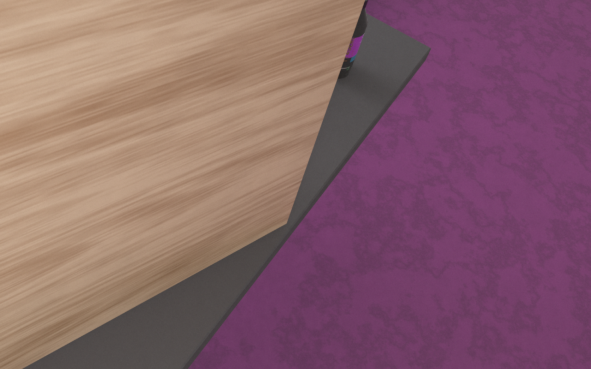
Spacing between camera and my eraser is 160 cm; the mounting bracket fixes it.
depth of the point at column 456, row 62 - 199.1 cm
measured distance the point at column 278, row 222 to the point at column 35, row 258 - 29.5 cm
